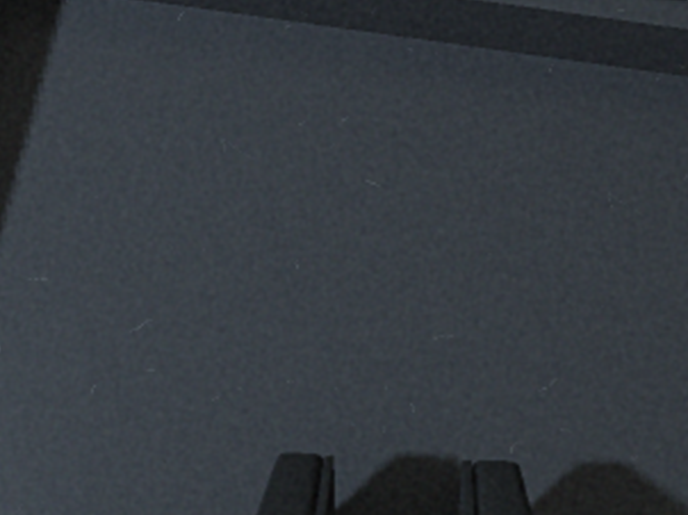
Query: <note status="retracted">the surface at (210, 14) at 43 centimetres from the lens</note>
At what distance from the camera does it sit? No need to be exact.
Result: 16 centimetres
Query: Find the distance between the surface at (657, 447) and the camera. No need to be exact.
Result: 14 centimetres
